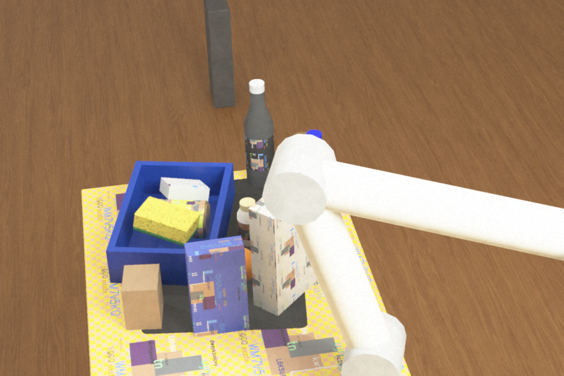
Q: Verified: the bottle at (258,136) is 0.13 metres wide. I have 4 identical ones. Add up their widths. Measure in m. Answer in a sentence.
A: It works out to 0.52 metres.
